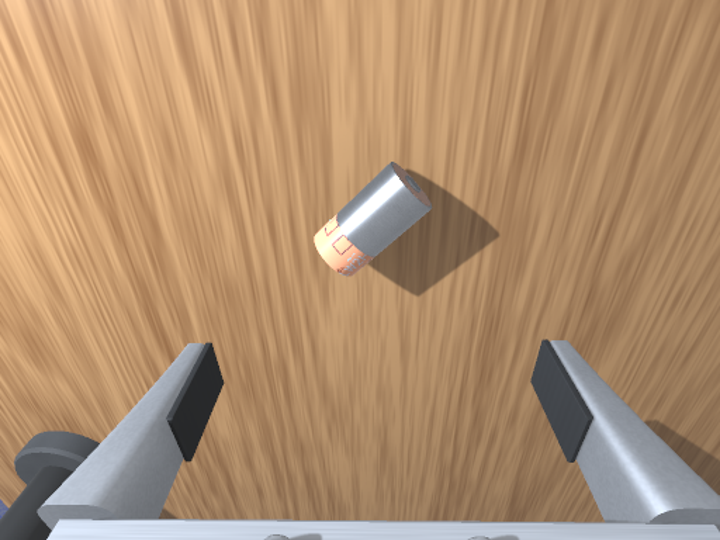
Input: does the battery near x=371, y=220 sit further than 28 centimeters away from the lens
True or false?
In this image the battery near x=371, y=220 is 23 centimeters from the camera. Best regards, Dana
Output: false
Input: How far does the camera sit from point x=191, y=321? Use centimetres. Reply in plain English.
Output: The camera sees point x=191, y=321 at a depth of 32.5 centimeters.
